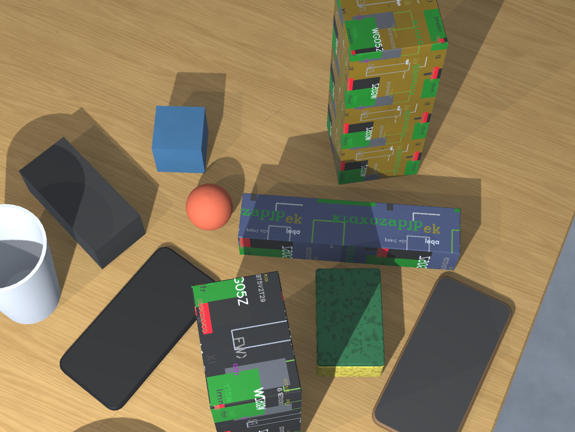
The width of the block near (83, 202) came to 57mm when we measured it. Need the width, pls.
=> 57mm
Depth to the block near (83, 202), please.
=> 910mm
